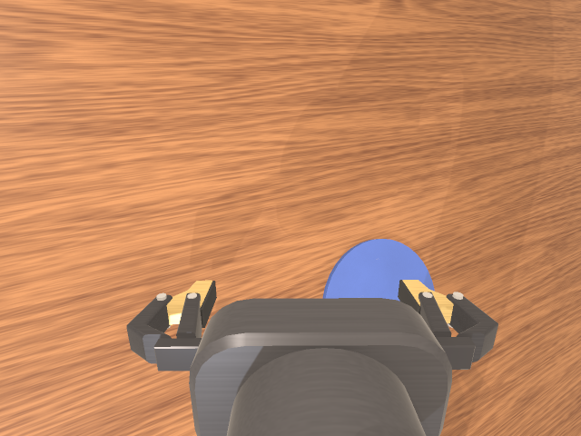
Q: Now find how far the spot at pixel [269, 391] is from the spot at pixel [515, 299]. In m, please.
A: 0.309
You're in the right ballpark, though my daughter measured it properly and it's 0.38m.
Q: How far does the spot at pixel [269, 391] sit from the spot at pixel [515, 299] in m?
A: 0.38
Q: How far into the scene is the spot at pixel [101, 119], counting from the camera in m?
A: 0.219
